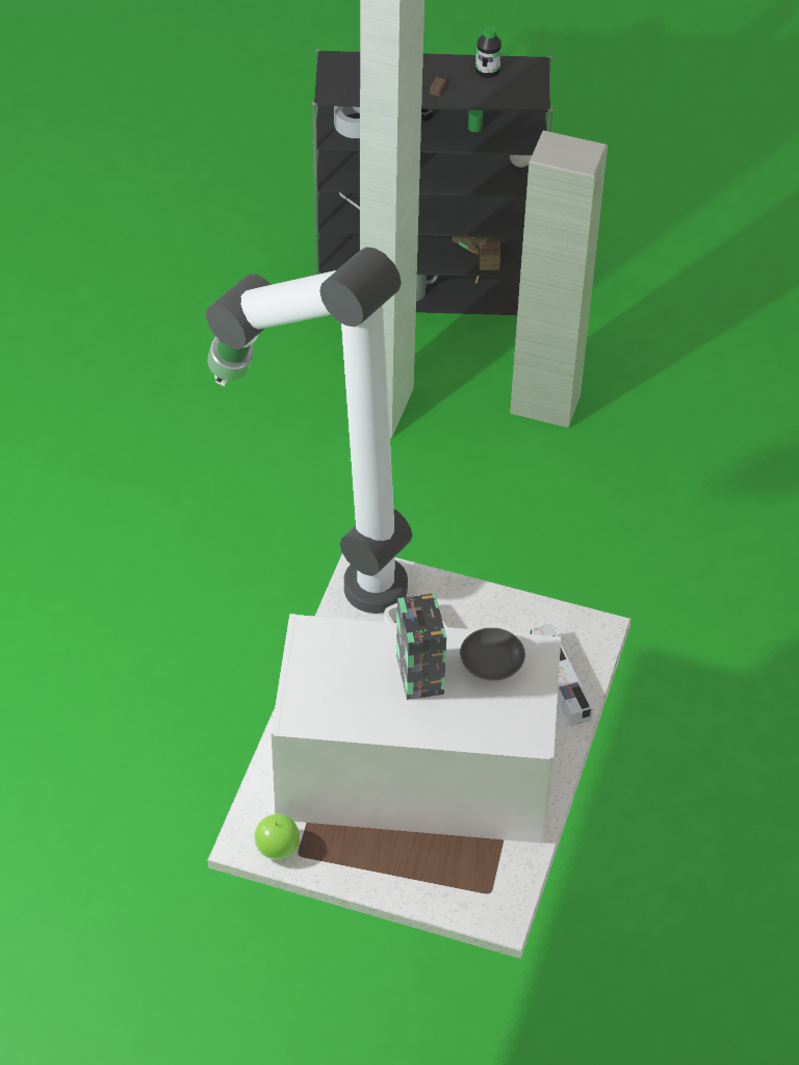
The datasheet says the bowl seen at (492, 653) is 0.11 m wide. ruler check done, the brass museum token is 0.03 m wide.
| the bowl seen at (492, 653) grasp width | 0.11 m |
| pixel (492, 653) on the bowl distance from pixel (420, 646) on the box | 0.21 m |
